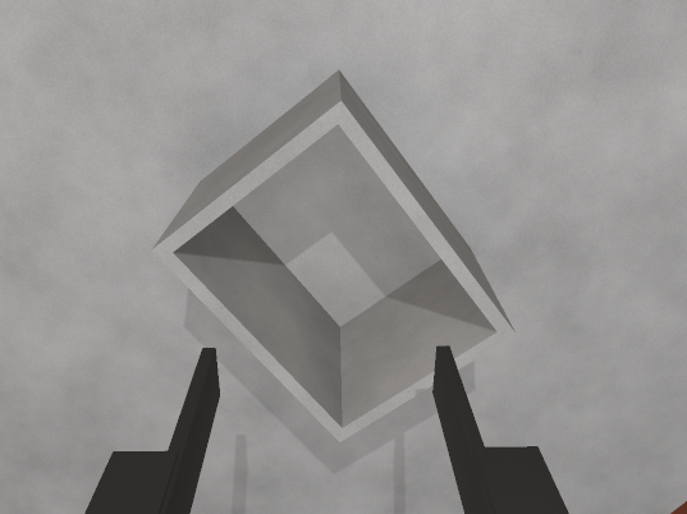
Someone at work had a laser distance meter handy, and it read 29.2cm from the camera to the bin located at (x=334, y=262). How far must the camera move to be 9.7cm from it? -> 19.5cm.
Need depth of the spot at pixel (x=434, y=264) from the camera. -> 29.3cm.
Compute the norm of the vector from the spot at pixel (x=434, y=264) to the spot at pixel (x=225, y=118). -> 11.8cm.
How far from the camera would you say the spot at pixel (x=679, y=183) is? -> 28.2cm.
